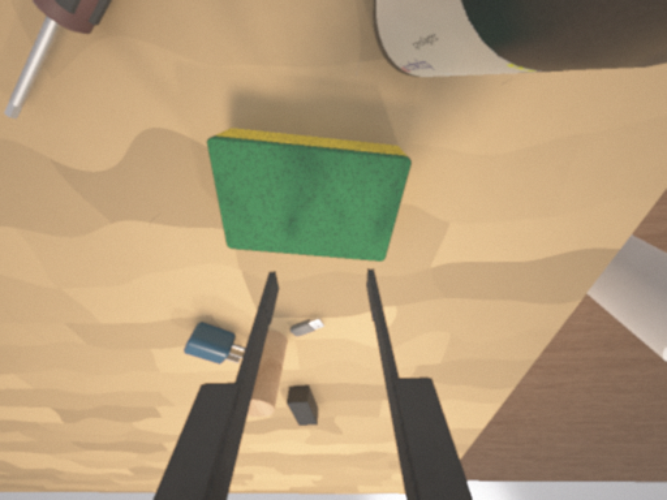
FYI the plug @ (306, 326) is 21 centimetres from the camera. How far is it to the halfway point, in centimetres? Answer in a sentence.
It works out to 10.5 centimetres.
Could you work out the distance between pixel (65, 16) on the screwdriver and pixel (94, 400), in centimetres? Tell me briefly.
Straight line: 41.5 centimetres.
